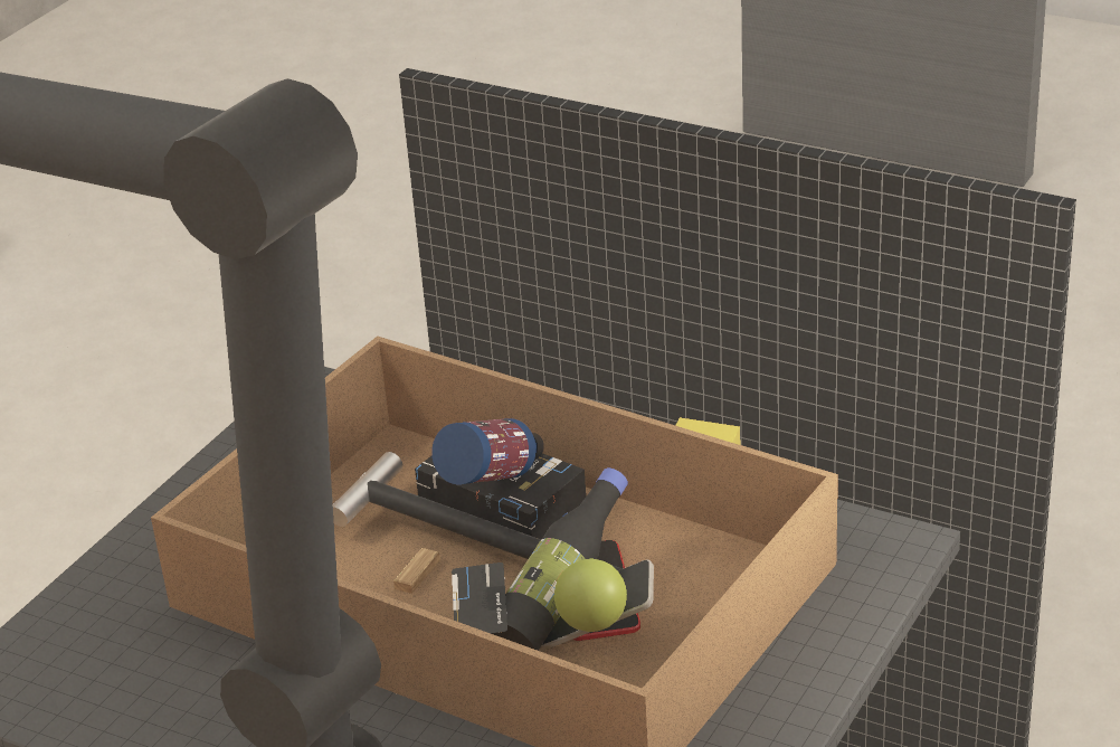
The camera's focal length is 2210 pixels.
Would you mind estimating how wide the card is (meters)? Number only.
0.05
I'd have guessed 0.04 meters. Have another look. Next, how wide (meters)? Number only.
0.05
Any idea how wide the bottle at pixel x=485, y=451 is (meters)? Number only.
0.06
